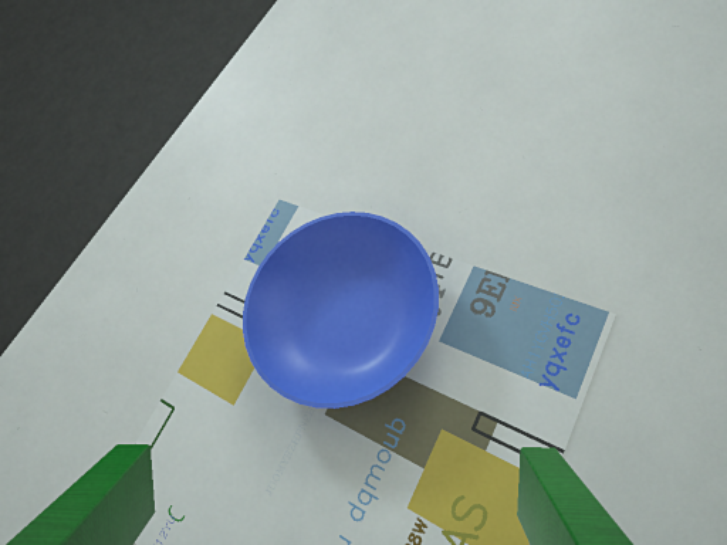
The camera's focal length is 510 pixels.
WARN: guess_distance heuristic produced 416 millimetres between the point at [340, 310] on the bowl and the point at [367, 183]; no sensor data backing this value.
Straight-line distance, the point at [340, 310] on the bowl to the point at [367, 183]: 107 millimetres.
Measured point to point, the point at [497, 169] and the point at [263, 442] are 252 millimetres apart.
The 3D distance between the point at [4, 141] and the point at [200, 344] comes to 2048 millimetres.
